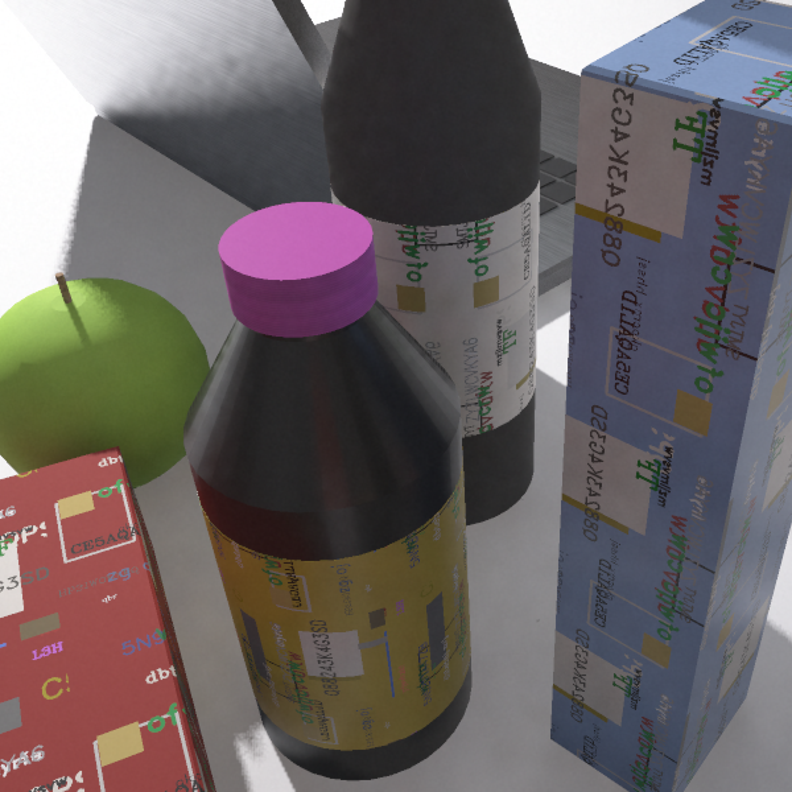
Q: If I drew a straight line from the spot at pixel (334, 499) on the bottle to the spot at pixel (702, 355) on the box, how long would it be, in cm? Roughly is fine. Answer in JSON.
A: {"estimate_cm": 8}
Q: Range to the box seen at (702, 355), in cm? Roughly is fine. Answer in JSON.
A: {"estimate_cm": 17}
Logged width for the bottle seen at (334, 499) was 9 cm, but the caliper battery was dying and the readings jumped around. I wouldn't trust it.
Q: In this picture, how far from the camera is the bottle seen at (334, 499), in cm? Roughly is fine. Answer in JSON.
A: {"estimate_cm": 20}
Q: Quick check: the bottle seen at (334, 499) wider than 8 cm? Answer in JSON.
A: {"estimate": false}
